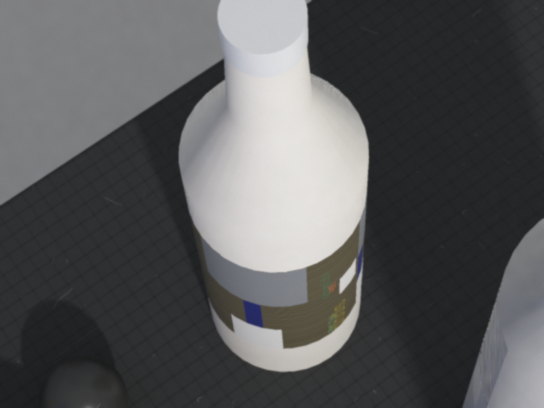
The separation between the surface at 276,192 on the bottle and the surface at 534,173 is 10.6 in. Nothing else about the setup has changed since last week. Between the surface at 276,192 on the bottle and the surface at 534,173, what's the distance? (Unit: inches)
10.6 in

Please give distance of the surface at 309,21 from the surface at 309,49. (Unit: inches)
~0.7 in

